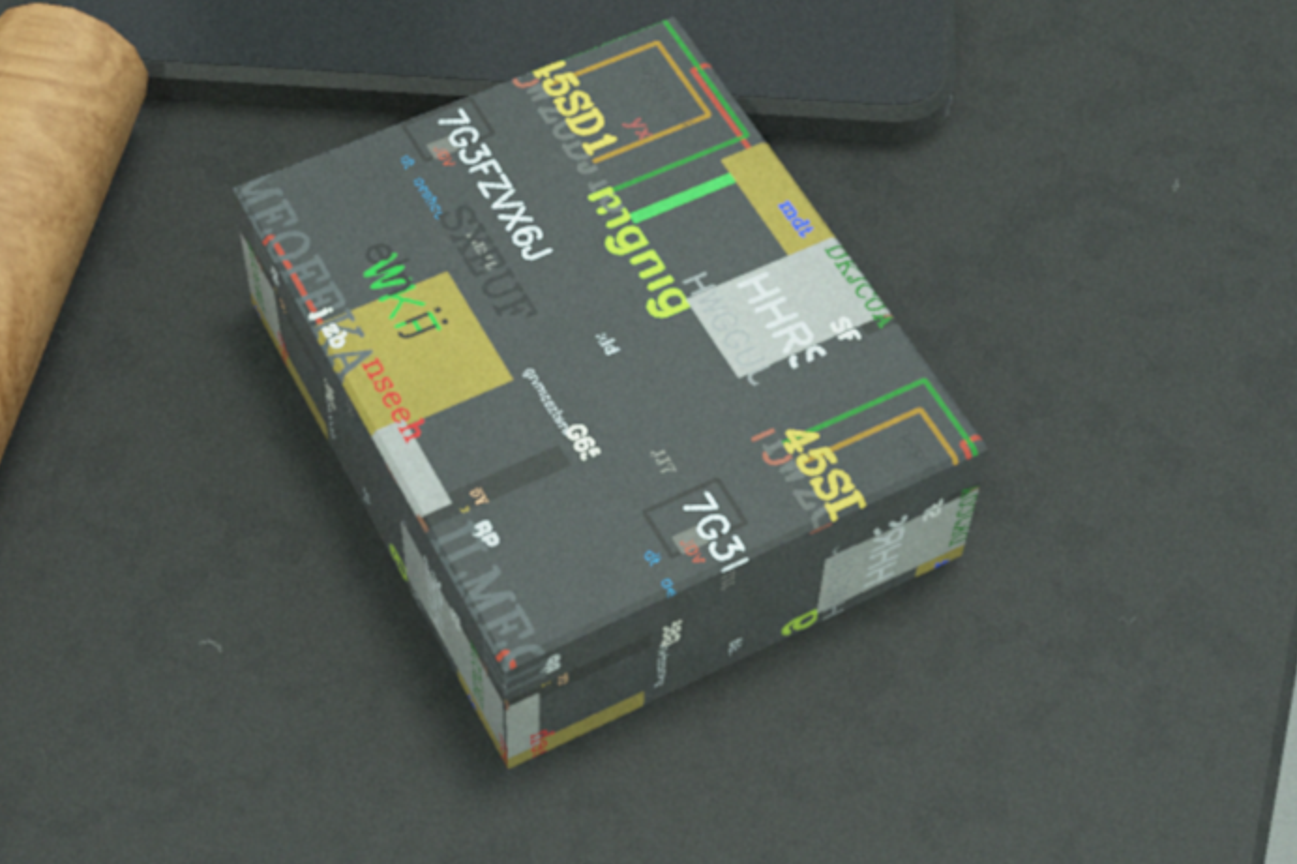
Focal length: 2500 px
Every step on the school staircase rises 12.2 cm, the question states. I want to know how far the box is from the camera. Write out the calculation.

Physical span ≈ 7.4 cm
Opposite edges: (362, 499), (836, 240)
Apparent span = sqrt((836 - 362)^2 + (499 - 240)^2) = 540 px
Distance = focal length * physical span / apparent span = 2500 * 7.4 / 540 = 34.3 cm
